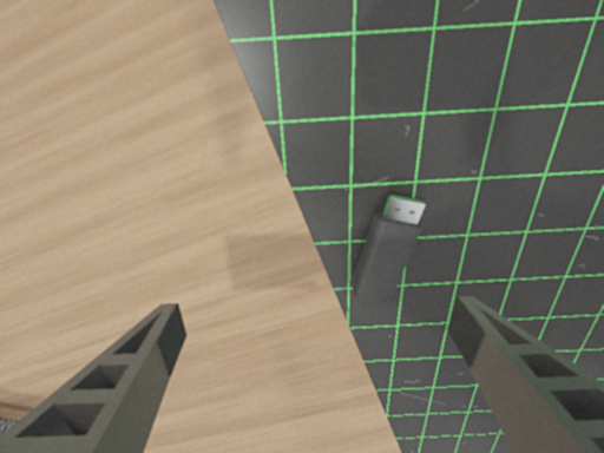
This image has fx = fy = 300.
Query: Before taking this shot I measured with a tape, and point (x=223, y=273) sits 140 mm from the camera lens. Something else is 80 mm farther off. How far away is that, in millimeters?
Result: It works out to 220 mm.
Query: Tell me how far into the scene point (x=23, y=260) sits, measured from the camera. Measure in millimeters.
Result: 135 mm from the camera.
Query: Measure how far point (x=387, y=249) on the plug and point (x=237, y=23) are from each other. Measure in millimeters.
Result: I get 99 mm.
